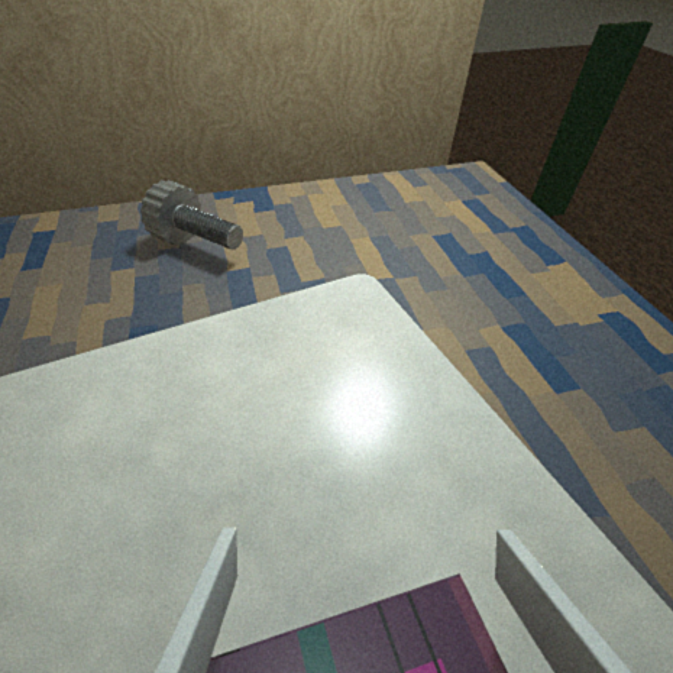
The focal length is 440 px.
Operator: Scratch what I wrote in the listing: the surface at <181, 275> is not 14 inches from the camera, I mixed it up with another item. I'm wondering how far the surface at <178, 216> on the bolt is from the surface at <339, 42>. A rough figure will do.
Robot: 11 inches
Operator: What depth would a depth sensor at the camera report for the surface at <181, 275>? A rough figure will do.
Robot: 13 inches
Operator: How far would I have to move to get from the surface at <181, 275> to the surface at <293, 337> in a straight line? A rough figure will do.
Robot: 4 inches
